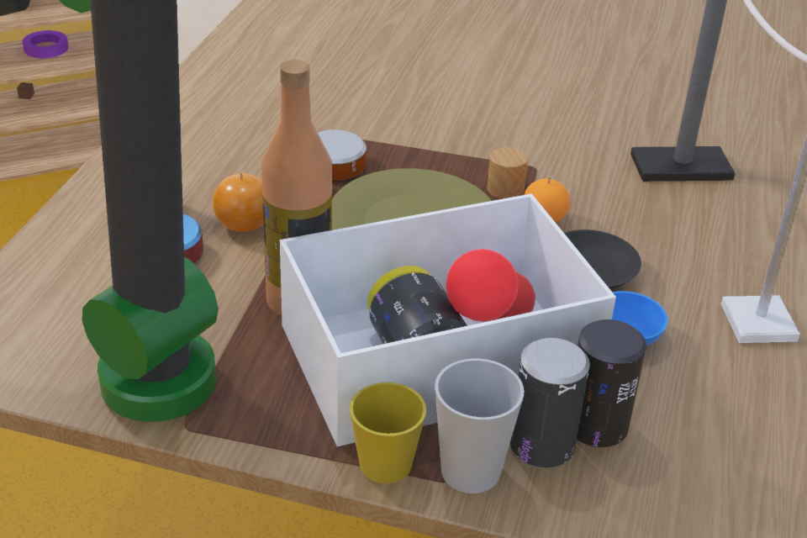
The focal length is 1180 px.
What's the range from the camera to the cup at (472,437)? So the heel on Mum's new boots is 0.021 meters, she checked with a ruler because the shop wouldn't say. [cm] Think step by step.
Actual size ≈ 12.9 cm
Endpoints: (477, 359), (486, 490)
Size in the image = √((486 - 477)² + (490 - 359)²) = 131 px
Depth = focal length × actual size / size in the image = 1180 × 12.9 / 131 = 116.2 cm
